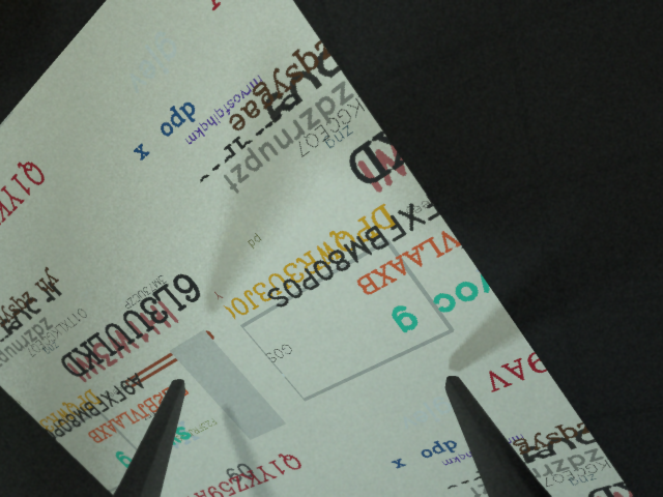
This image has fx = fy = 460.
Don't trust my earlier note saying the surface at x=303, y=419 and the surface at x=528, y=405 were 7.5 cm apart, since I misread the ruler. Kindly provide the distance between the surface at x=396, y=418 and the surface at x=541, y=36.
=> 13.6 cm
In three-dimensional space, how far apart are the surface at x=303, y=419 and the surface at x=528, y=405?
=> 8.4 cm
